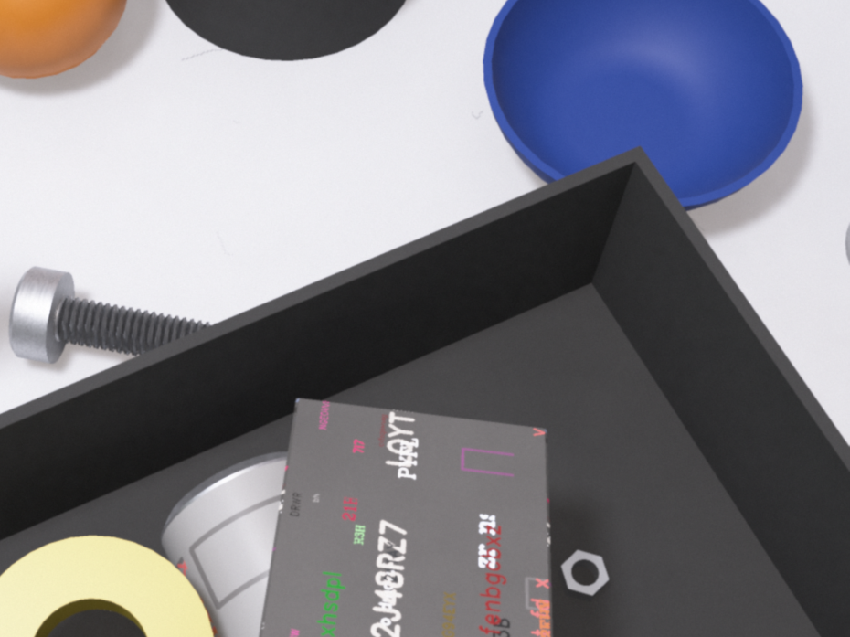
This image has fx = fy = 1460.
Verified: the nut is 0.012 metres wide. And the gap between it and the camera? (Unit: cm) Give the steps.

Actual span ≈ 1.2 cm, as given
Opposite edges: (565, 594), (601, 558)
Span in the image = √((601 - 565)² + (594 - 558)²) = 51 px
Depth = focal length × actual span / span in the image = 1460 × 1.2 / 51 = 34.4 cm
